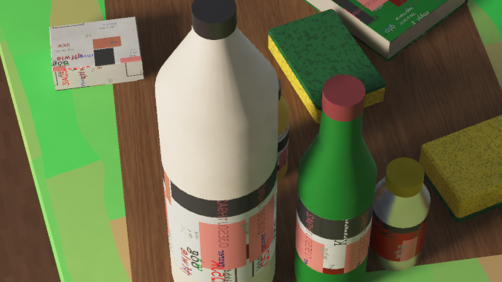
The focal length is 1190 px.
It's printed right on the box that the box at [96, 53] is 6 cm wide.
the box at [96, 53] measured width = 6 cm
